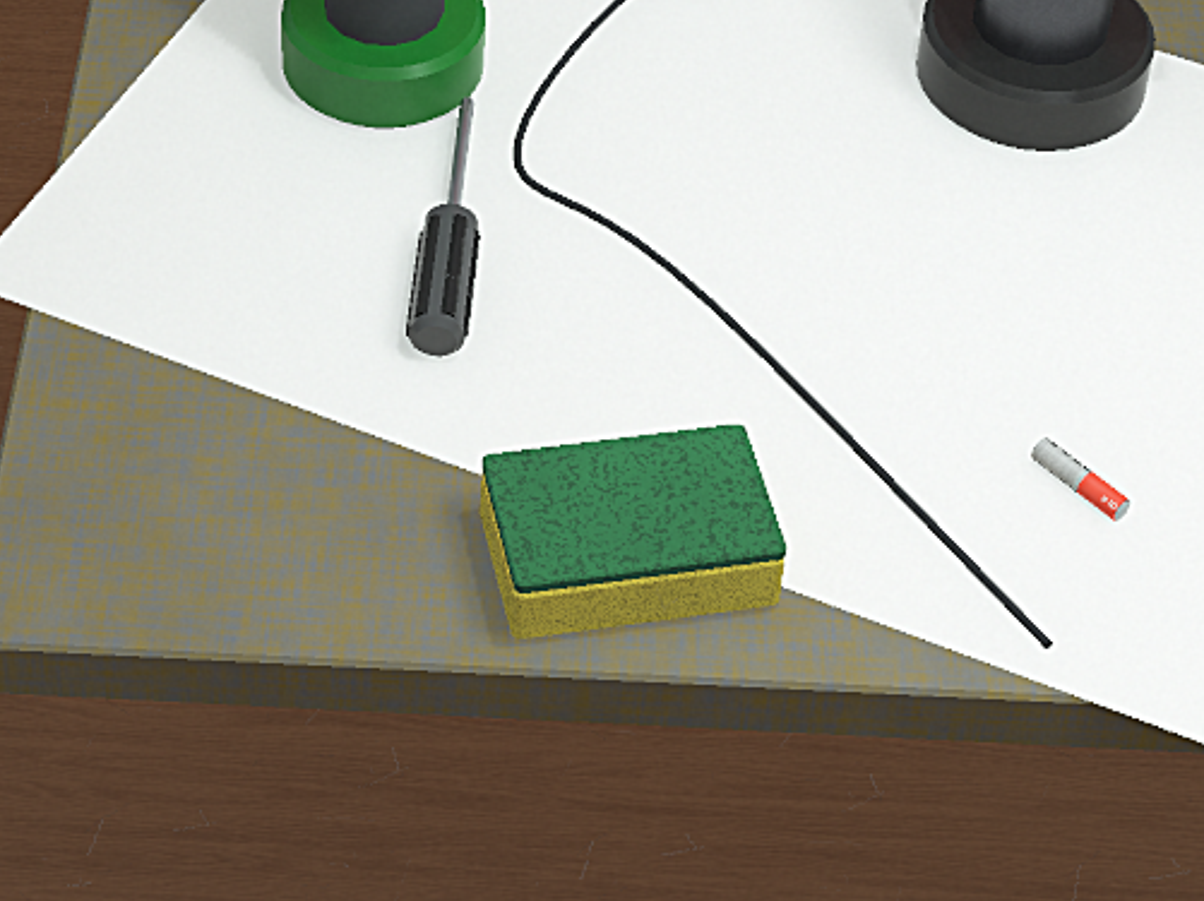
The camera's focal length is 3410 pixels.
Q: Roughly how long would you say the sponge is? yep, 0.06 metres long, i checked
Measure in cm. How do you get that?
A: Actual size = 6.0 cm (as stated)
So the length is 6.0 cm.
